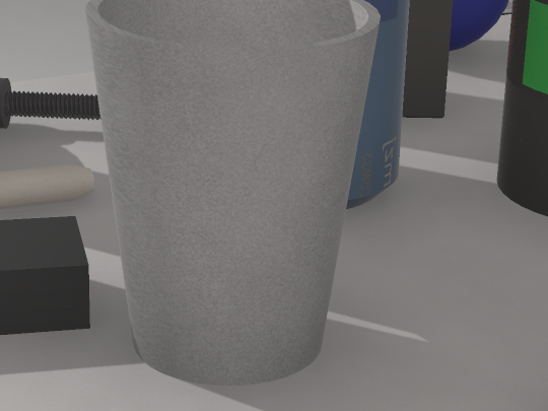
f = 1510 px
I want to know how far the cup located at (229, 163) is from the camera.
about 14.2 inches
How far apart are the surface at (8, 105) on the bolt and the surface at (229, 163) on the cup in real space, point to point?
about 9 inches
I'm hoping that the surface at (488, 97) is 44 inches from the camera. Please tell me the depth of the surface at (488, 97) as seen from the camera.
about 24.8 inches
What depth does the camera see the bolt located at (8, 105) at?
about 22.4 inches
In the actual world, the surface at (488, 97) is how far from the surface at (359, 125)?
about 10.1 inches
